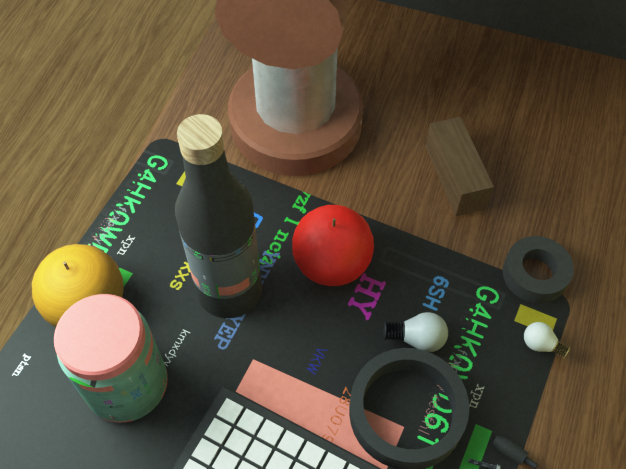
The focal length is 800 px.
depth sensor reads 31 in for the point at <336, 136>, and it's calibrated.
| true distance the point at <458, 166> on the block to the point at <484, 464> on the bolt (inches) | 10.9 |
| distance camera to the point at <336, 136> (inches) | 31 |
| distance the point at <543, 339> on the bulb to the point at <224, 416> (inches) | 11 |
